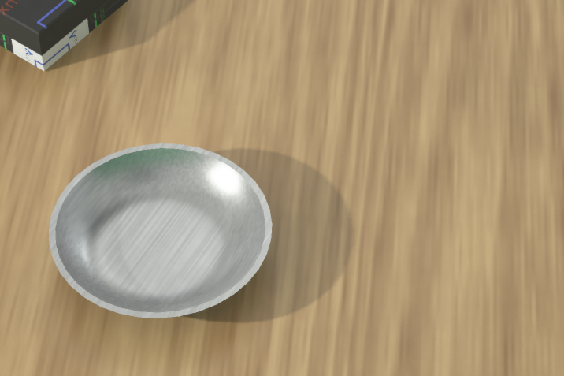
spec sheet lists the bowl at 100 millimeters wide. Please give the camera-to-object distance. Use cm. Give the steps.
True size ≈ 10.0 cm (as stated)
Edge pixels: (49, 230), (271, 230)
Size in pixels = 271 - 49 = 222 px
Focal length ≈ 1530 px
Depth = focal length * true size / size in pixels = 1530 * 10.0 / 222 = 68.9 cm
